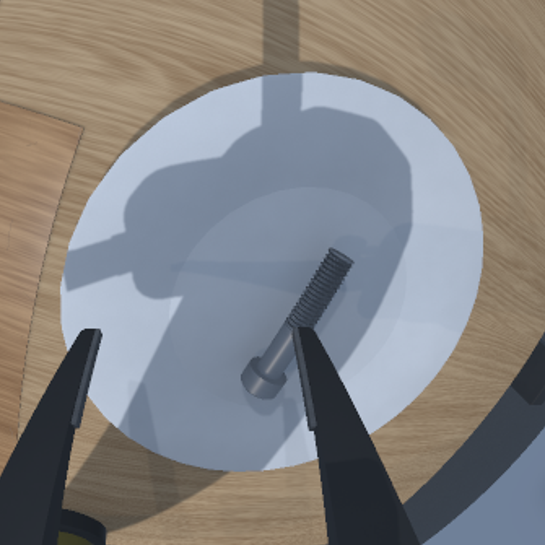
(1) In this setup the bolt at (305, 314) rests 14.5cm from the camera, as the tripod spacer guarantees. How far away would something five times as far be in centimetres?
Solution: 72.5
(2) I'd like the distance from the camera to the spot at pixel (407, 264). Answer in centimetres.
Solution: 16.8
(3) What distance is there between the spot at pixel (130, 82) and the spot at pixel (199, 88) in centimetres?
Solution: 2.5
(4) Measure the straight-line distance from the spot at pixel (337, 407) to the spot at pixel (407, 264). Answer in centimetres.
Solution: 10.2
